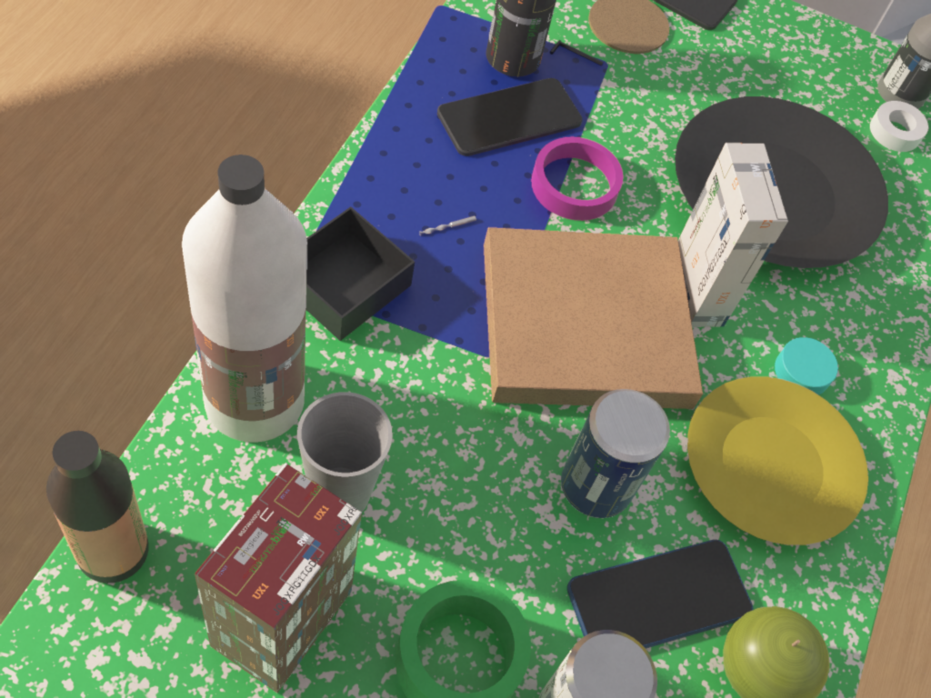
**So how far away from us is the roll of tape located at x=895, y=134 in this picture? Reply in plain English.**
The z-distance from the camera to the roll of tape located at x=895, y=134 is 126 cm.

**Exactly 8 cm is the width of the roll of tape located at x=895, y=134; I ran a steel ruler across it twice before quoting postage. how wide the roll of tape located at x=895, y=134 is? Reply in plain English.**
The roll of tape located at x=895, y=134 has a width of 8 cm.

